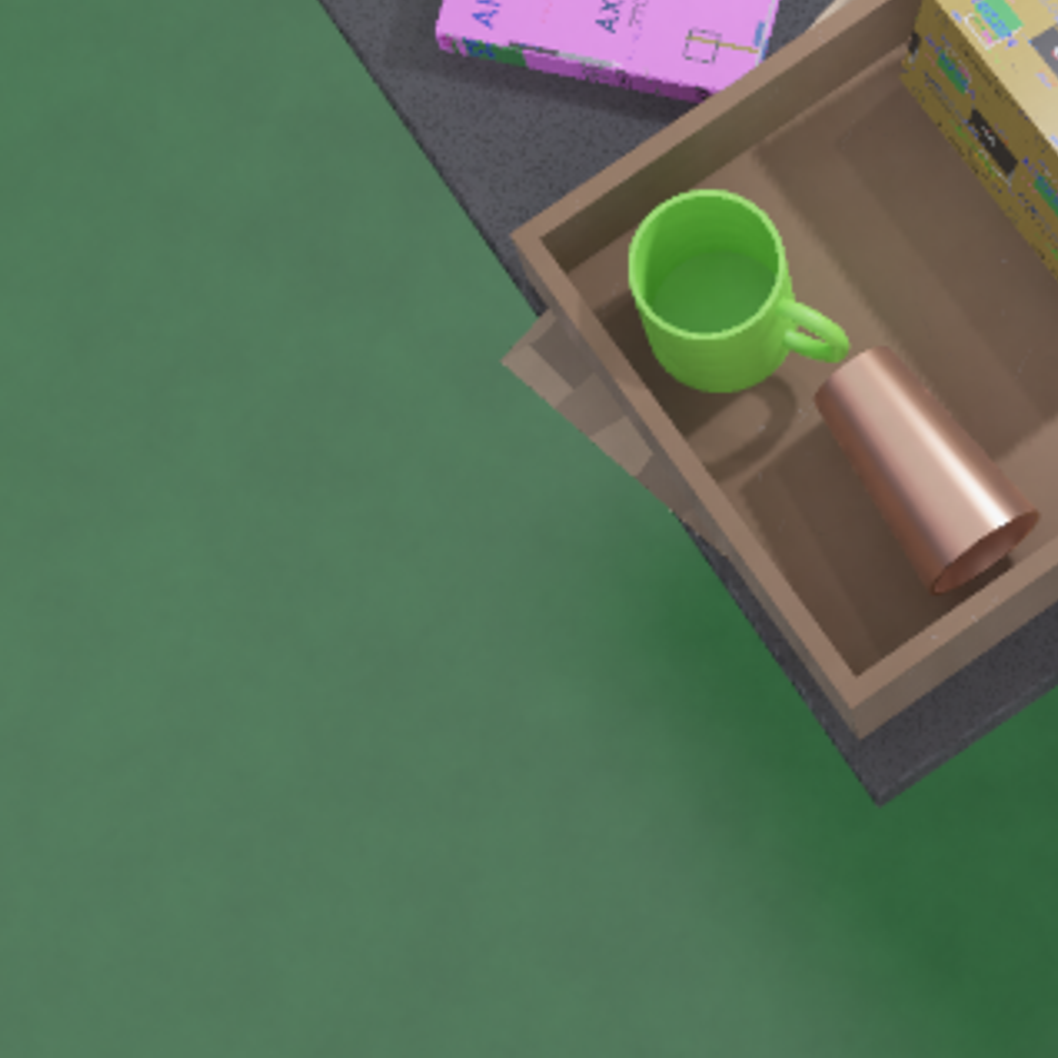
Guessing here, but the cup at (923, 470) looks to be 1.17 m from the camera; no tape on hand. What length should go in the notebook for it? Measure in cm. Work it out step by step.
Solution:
Depth ~ 210.0 cm
Endpoints: (830, 377), (994, 564)
Size in pixels = sqrt((994 - 830)**2 + (564 - 377)**2) = 249 px
Focal length ~ 4160 px
Real size = depth * size in pixels / focal length = 210.0 * 249 / 4160 = 12.6 cm
